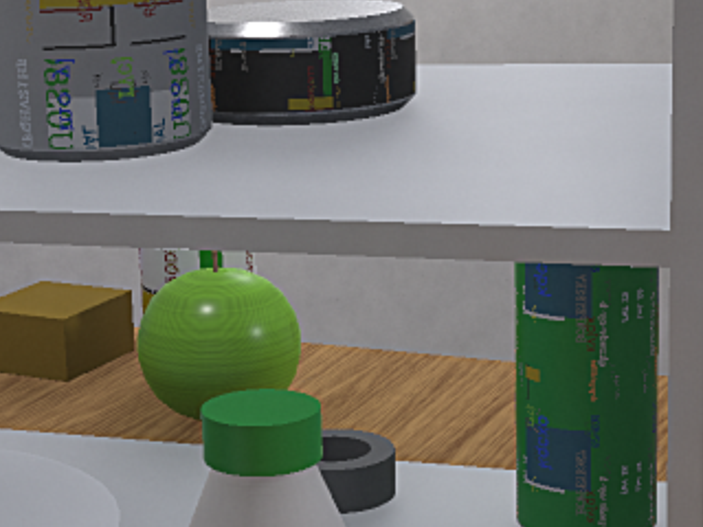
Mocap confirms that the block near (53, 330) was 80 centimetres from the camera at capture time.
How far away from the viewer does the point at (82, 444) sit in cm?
That's 69.8 centimetres.
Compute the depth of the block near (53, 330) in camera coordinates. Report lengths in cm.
The camera is 80 centimetres from the block near (53, 330).
